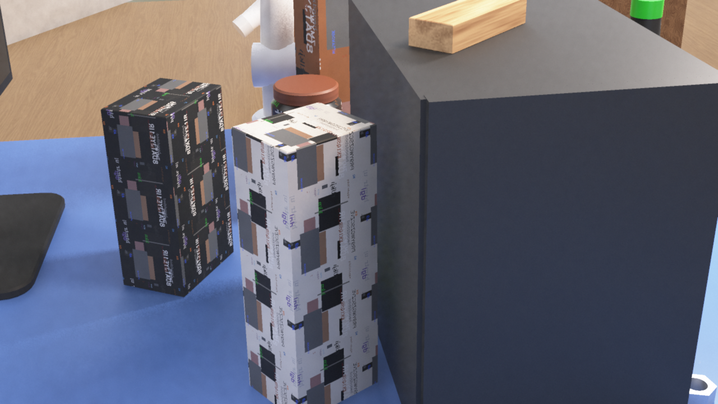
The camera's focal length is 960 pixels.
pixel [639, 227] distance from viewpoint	24.6 in
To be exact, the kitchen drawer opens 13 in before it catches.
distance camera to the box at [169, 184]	32.3 in
